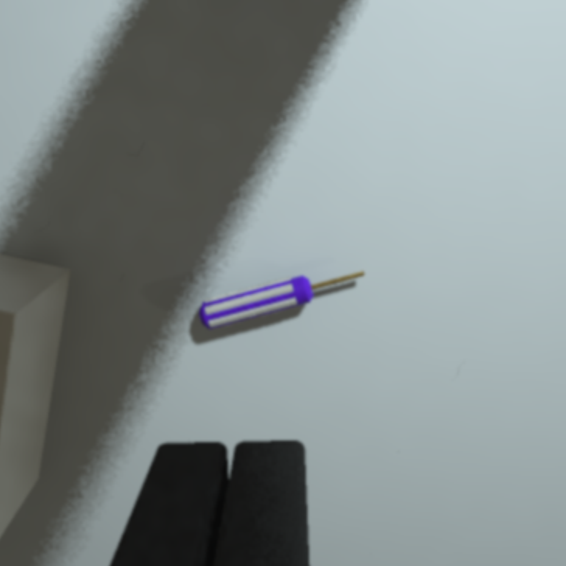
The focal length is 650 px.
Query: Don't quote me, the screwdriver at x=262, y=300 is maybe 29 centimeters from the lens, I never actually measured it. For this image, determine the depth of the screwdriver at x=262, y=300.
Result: 37.9 centimeters
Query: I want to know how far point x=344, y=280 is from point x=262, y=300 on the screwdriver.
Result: 4.9 centimeters
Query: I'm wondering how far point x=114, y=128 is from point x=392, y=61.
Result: 16.1 centimeters
